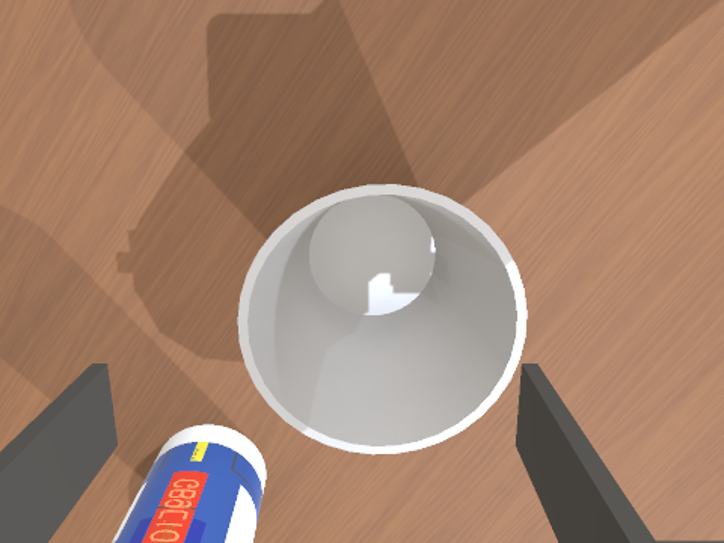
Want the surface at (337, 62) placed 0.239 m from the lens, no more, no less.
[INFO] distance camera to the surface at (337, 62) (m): 0.245
